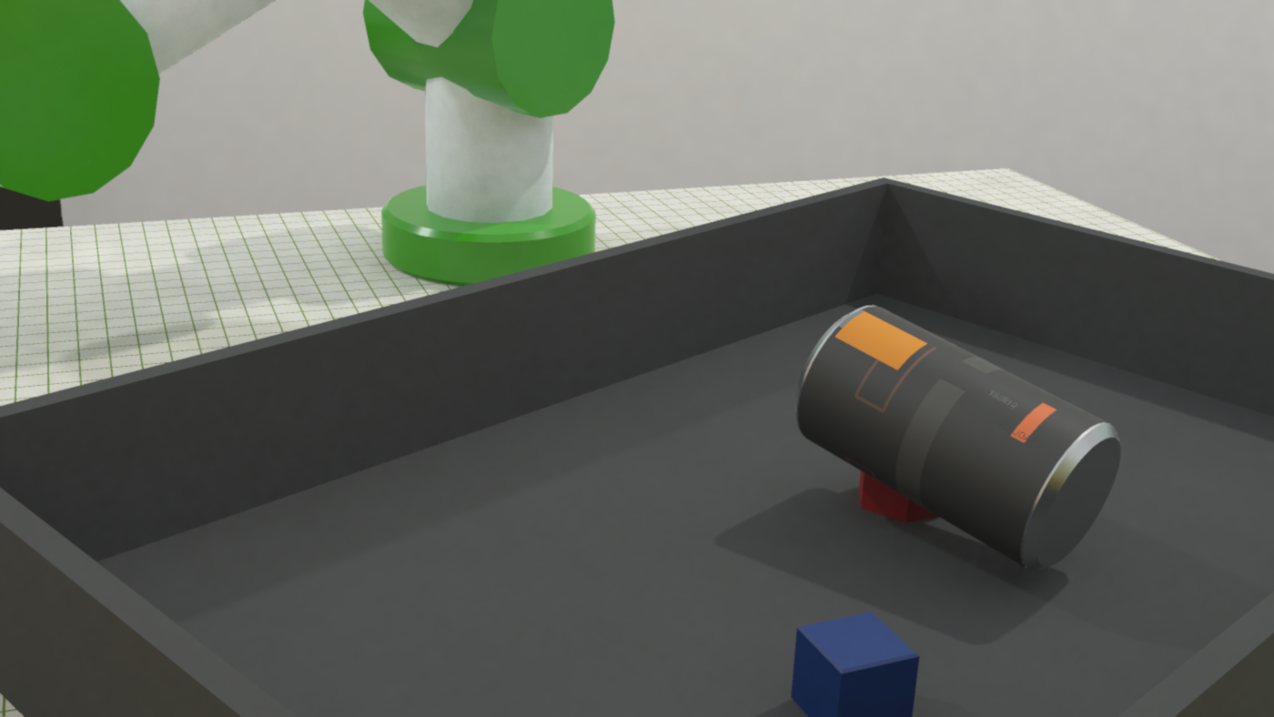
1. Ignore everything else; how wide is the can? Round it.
About 6 centimetres across.
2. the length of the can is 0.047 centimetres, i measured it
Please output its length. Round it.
Roughly 13 centimetres. The 0.047 centimetres figure must have the wrong number or unit.
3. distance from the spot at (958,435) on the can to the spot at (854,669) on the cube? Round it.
The distance is about 13 centimetres.
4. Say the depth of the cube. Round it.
50 centimetres.
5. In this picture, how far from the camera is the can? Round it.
It's roughly 59 centimetres from the lens.
